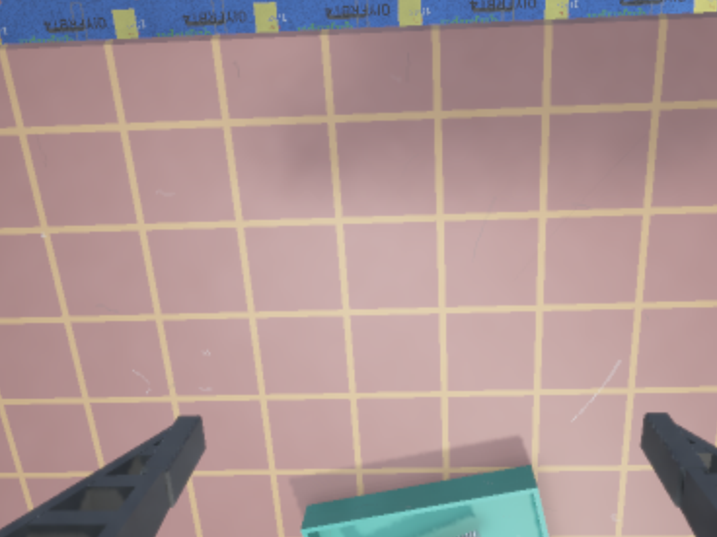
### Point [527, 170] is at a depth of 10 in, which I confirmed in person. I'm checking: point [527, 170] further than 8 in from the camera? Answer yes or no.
Yes

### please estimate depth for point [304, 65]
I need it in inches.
10 in

